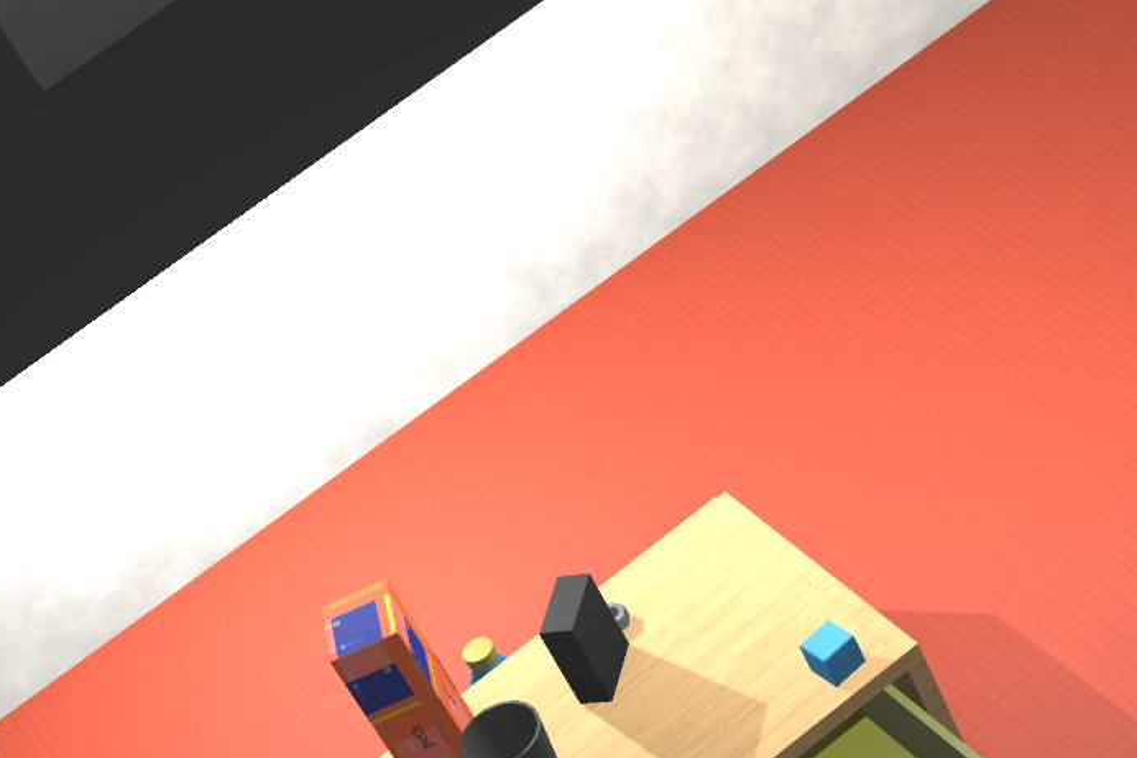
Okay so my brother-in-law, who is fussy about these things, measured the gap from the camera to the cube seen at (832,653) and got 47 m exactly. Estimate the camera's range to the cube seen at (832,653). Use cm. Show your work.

47 m can't be right, so I'll go by the picture.
True size ≈ 4.2 cm
Edge pixels: (814, 669), (852, 635)
Size in the image = √((852 − 814)² + (669 − 635)²) = 51 px
Focal length ≈ 3020 px
Depth = focal length × true size ÷ size in the image = 3020 × 4.2 ÷ 51 = 248.7 cm
